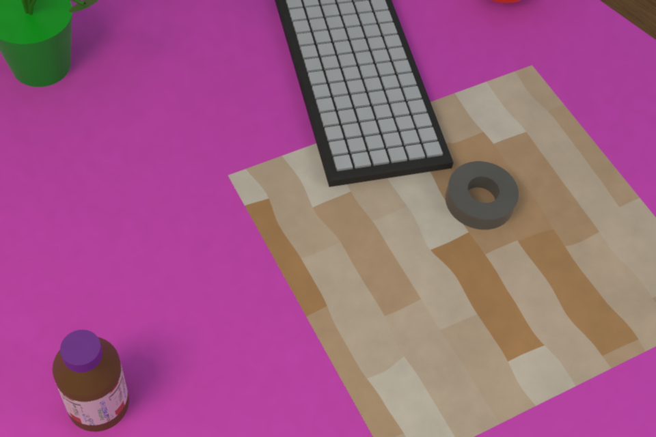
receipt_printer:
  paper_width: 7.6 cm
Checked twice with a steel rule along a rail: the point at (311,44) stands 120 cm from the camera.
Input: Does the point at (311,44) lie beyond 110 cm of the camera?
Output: yes
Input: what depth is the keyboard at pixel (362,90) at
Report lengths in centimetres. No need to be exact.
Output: 116 cm
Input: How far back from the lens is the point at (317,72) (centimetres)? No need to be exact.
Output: 117 cm
